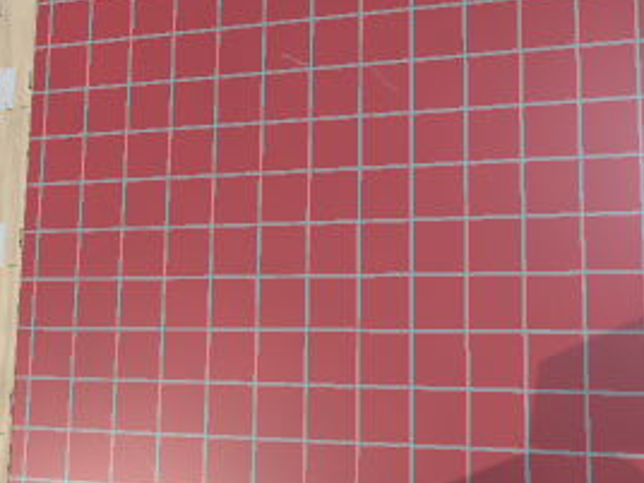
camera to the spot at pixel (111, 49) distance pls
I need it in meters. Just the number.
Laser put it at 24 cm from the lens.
0.24
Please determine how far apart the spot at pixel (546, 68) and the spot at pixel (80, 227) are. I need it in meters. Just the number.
0.11
